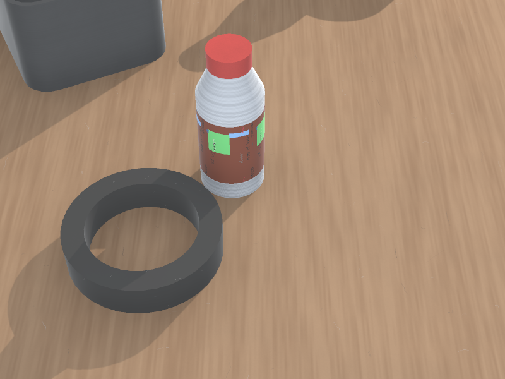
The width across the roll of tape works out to 10.4 cm.
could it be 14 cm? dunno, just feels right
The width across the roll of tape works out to 10.4 cm.
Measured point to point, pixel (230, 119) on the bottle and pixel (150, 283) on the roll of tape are 11.8 cm apart.
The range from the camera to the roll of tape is 51.7 cm.
